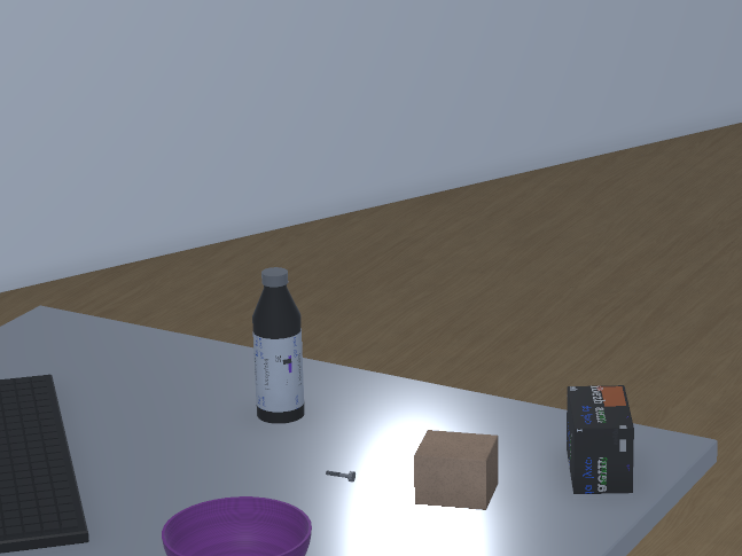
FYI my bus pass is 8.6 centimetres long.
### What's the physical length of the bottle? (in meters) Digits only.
0.19

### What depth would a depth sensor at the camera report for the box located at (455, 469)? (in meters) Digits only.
2.41

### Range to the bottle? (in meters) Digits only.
2.6

